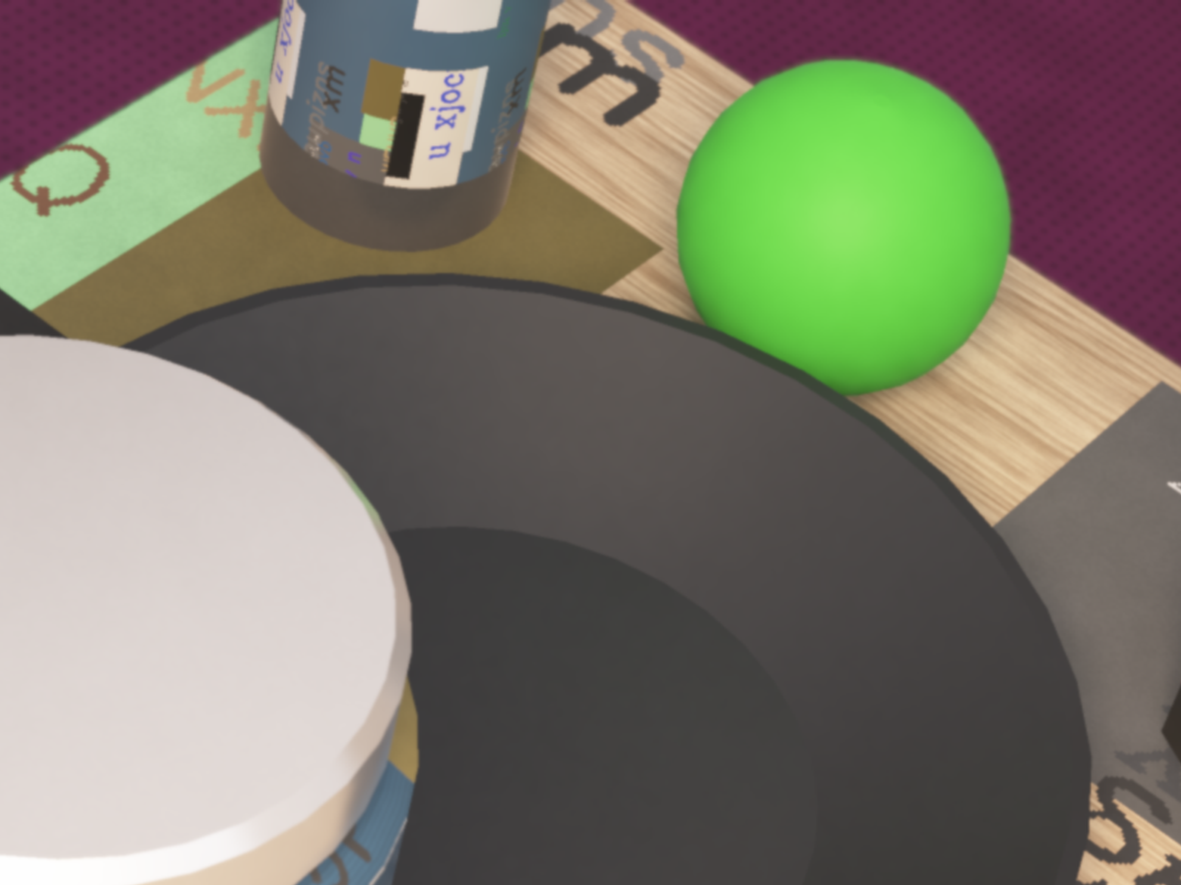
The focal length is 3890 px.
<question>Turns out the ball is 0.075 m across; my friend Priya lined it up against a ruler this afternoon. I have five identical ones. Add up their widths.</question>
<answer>0.375 m</answer>
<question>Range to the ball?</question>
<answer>0.858 m</answer>
